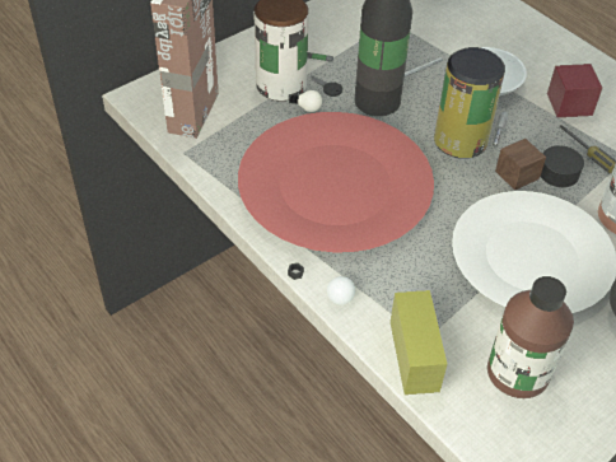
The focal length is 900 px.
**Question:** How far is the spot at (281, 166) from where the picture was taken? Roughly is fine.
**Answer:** 108 cm

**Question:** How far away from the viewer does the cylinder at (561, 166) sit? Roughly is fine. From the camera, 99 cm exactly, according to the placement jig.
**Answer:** 99 cm

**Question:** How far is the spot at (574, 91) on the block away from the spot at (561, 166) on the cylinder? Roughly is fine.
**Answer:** 11 cm

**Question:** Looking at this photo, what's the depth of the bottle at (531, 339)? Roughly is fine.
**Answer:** 76 cm

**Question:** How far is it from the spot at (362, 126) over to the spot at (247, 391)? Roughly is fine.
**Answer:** 61 cm

